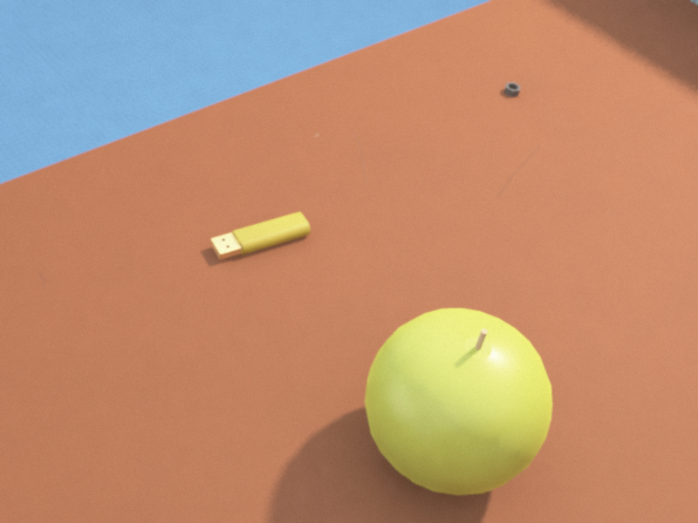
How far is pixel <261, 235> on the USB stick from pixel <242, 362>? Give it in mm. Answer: 76 mm.
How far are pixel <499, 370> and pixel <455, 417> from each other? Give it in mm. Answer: 25 mm.
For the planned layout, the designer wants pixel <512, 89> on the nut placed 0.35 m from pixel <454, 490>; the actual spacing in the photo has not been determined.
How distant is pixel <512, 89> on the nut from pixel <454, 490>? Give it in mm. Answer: 324 mm.
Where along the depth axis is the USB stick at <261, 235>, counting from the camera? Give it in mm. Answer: 447 mm.
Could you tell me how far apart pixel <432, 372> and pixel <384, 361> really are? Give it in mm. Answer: 25 mm.
